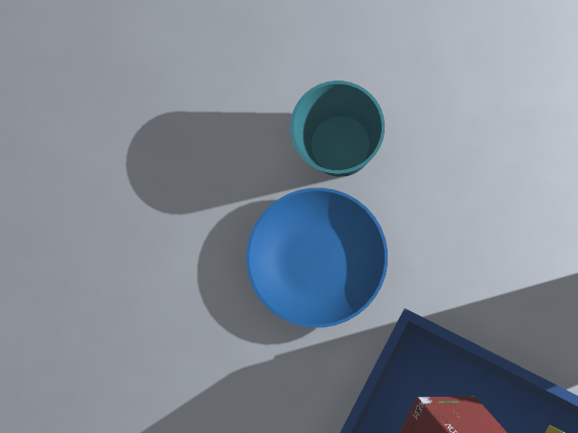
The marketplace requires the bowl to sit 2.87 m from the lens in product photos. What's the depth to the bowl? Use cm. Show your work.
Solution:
True span ~ 13.0 cm
Edge pixels: (246, 257), (387, 257)
Span in pixels = 387 - 246 = 141 px
Focal length ~ 3030 px
Depth = focal length * true span / span in pixels = 3030 * 13.0 / 141 = 279.4 cm
